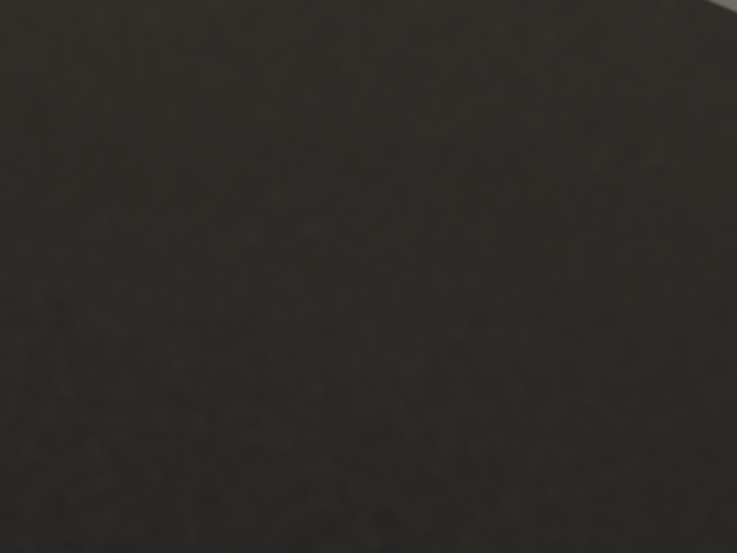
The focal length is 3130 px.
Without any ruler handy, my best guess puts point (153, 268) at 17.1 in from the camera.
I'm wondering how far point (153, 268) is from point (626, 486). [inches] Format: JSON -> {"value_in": 2.8}
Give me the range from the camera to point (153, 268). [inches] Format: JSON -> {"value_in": 16.4}
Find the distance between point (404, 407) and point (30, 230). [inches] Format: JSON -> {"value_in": 2.3}
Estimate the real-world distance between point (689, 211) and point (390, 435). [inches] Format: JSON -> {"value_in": 2.4}
